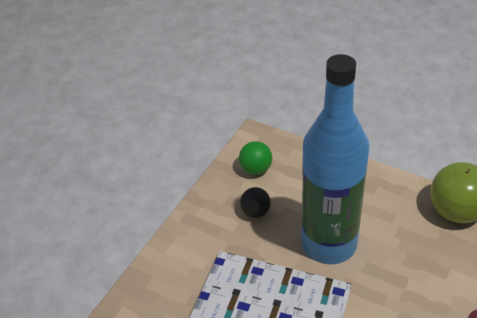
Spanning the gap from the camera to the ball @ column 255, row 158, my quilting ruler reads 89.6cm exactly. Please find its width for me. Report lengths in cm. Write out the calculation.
Depth = 89.6 cm (given)
Edges: (239, 157), (271, 157)
Apparent size = 271 - 239 = 32 px
Focal length ≈ 610 px
Physical size = depth · apparent size / focal length = 89.6 · 32 / 610 = 4.7 cm
